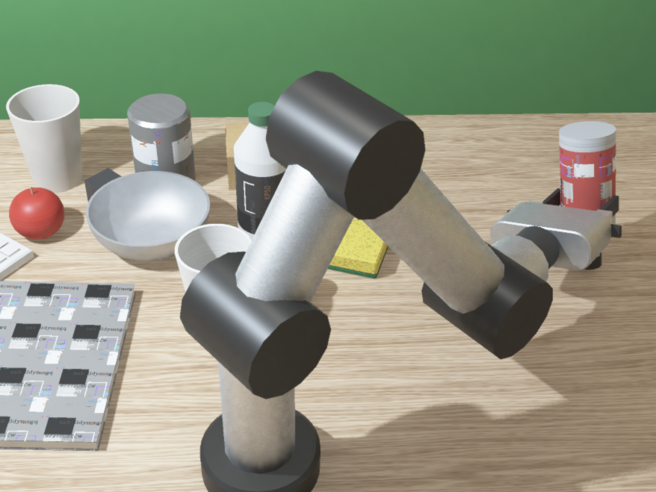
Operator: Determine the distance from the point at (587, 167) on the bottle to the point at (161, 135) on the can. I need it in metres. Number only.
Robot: 0.49
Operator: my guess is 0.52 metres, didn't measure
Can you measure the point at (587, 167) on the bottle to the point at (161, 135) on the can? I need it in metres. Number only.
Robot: 0.49
